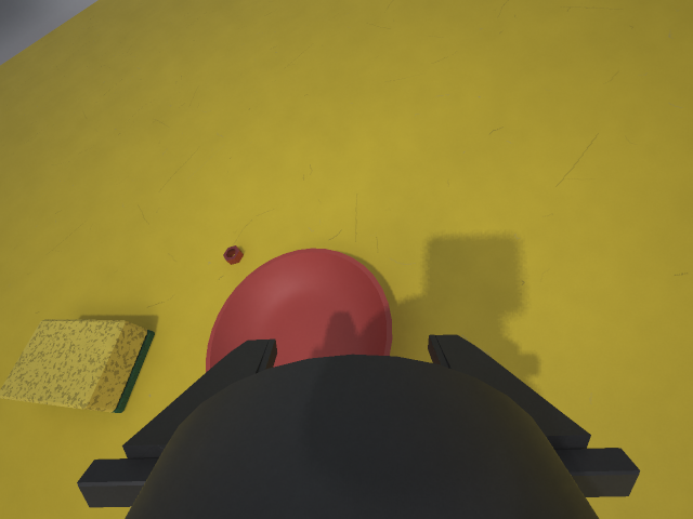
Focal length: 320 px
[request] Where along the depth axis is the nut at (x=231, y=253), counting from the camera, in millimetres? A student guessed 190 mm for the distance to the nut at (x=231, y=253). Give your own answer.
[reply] I'd say 261 mm.
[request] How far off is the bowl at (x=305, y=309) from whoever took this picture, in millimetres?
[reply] It's 213 mm away.
